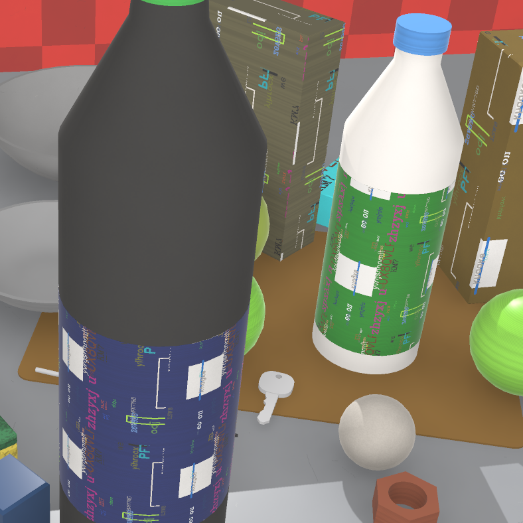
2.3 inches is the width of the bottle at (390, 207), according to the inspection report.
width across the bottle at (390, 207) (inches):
2.3
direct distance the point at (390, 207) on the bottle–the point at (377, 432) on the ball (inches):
4.4
